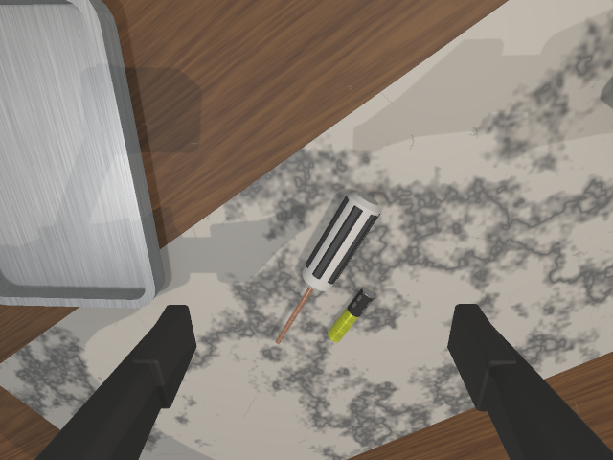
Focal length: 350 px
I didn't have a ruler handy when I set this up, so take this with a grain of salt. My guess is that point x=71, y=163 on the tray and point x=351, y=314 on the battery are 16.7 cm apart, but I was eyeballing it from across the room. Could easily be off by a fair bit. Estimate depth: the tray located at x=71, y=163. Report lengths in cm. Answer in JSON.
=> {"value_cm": 20.7}
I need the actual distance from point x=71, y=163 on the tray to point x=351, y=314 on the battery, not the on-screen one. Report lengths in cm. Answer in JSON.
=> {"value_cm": 19.8}
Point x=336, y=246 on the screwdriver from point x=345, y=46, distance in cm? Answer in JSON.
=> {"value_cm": 10.7}
